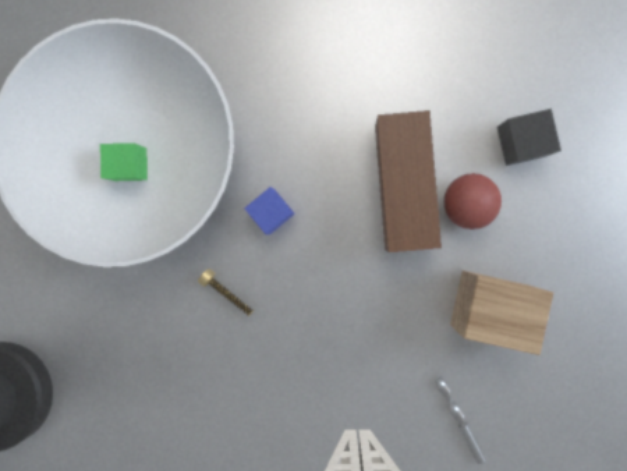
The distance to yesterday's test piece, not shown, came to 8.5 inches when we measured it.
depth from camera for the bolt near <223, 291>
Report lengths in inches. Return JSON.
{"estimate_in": 18.4}

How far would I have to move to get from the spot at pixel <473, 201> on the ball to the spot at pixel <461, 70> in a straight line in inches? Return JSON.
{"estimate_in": 4.8}

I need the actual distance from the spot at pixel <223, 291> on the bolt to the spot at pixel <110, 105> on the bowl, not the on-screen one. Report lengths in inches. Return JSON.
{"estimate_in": 7.4}

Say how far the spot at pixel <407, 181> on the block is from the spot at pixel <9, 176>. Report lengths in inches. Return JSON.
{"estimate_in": 12.2}

